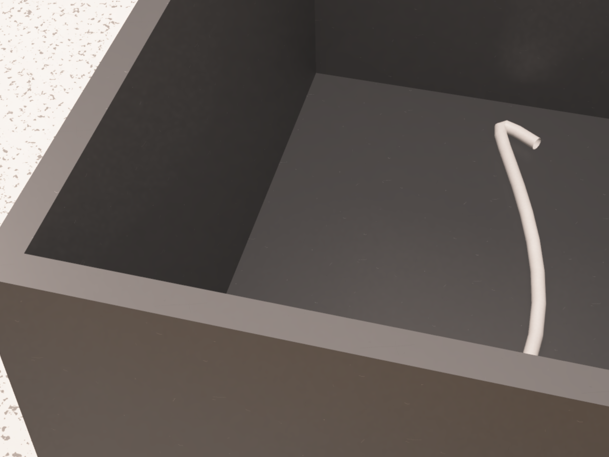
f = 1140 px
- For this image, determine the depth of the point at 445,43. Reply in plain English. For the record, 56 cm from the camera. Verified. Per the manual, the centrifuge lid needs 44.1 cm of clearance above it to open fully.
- That's 56 cm.
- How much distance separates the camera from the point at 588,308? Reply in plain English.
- 48.6 cm.
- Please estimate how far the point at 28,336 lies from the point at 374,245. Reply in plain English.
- I get 23.9 cm.
